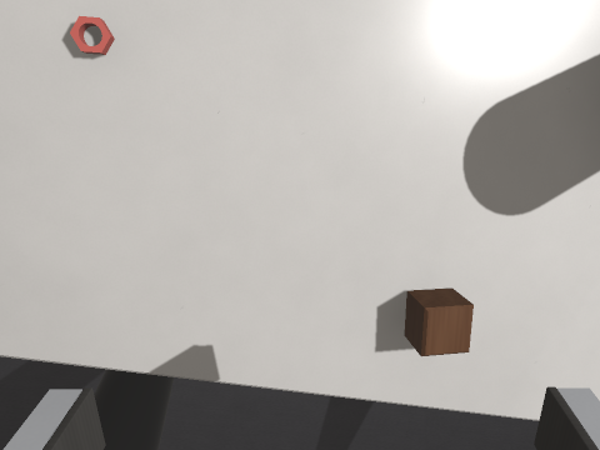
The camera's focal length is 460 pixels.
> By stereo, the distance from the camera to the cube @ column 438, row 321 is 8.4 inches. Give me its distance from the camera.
It's 8.4 inches away.
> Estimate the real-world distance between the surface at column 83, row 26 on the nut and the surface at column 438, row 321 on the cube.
It comes to 7.7 inches.
